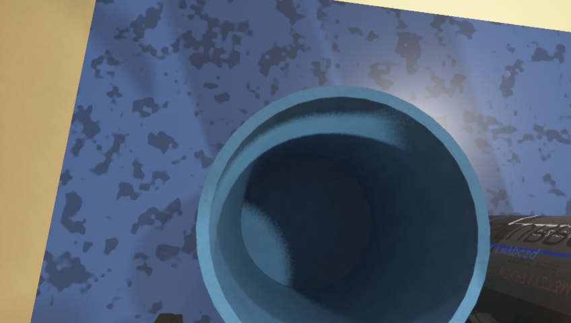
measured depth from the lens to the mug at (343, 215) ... 196 mm
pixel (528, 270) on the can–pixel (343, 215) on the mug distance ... 94 mm
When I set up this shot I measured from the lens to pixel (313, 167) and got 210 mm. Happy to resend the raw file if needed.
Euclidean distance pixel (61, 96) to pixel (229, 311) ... 178 mm
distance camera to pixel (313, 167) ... 210 mm
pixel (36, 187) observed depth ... 208 mm
